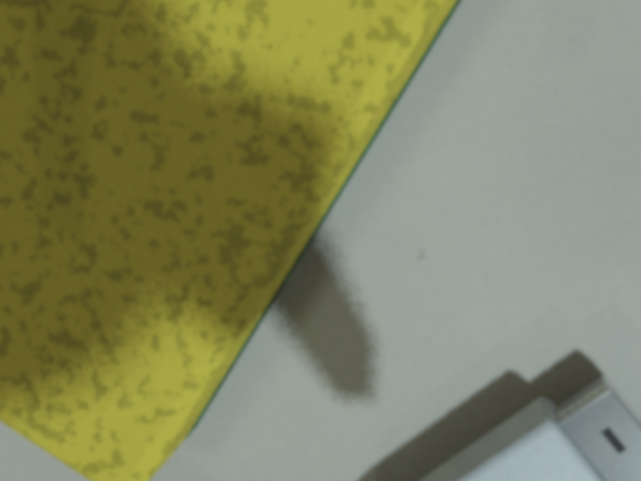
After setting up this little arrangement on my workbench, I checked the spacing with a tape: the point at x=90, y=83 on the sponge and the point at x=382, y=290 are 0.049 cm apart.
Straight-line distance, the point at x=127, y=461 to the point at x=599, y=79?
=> About 0.079 m
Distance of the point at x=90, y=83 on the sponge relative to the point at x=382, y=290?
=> I think there's been a mix-up: it looks like 0.049 m, not 0.049 cm.
